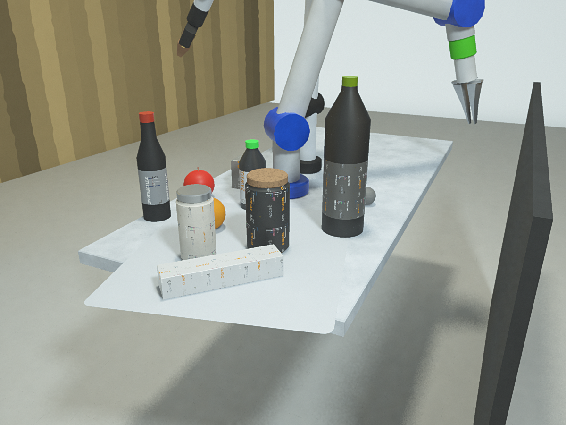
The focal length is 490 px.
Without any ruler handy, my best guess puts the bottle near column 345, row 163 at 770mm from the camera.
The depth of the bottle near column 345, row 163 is 930mm.
